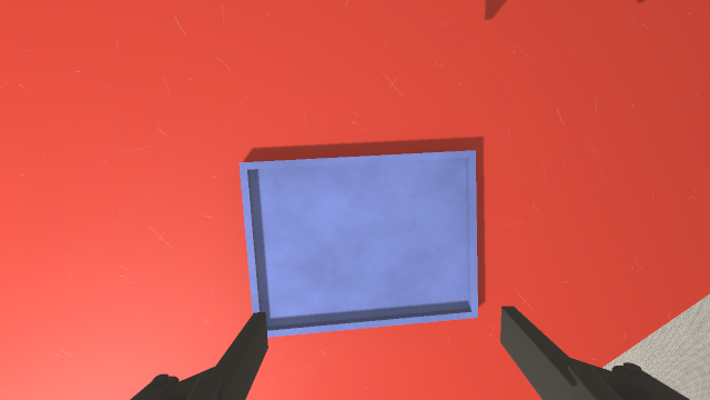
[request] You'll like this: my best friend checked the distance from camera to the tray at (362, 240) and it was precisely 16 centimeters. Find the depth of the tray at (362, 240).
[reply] 16 centimeters
